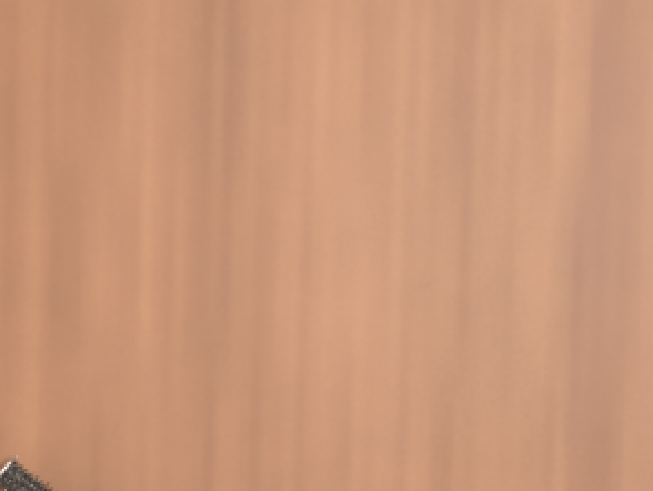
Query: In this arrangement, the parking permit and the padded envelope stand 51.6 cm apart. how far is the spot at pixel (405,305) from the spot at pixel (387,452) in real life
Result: Straight line: 2.3 cm.
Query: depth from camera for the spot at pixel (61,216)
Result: Depth: 18 cm.
